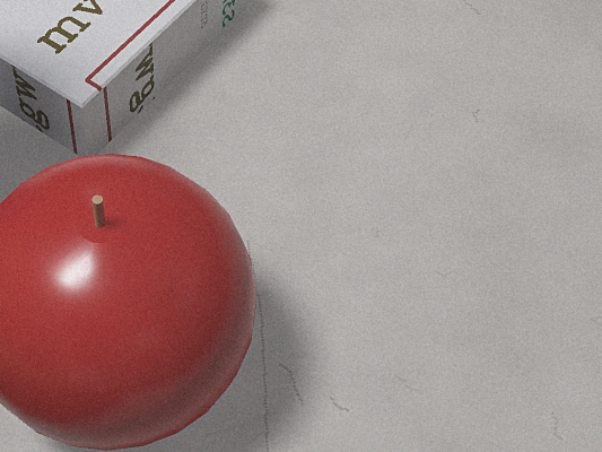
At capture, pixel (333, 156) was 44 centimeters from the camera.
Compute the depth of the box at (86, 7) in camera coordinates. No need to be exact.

Depth: 43 centimeters.

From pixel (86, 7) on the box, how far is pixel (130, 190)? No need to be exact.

12 centimeters

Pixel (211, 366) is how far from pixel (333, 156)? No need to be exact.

Straight line: 12 centimeters.

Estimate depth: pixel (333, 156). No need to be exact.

44 centimeters.

